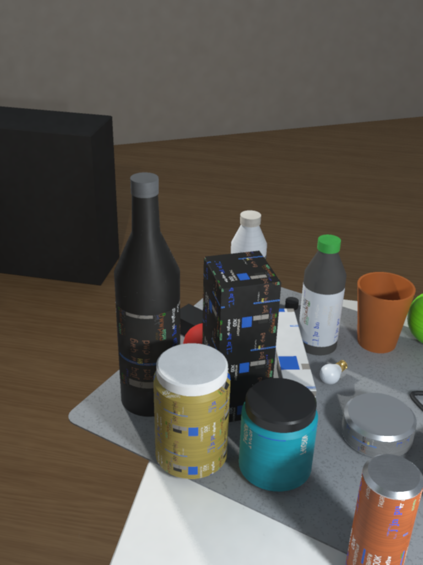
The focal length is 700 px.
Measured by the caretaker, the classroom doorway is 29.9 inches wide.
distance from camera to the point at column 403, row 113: 157.3 inches
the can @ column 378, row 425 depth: 32 inches
